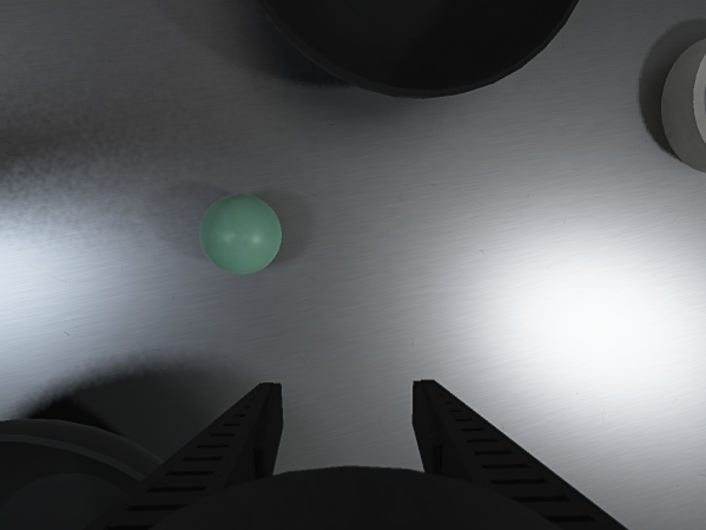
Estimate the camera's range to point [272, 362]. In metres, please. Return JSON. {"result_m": 0.28}
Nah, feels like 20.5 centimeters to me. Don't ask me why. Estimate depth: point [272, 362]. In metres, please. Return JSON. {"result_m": 0.28}
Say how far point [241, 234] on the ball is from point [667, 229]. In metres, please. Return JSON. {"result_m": 0.287}
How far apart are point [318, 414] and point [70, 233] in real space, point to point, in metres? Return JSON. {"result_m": 0.176}
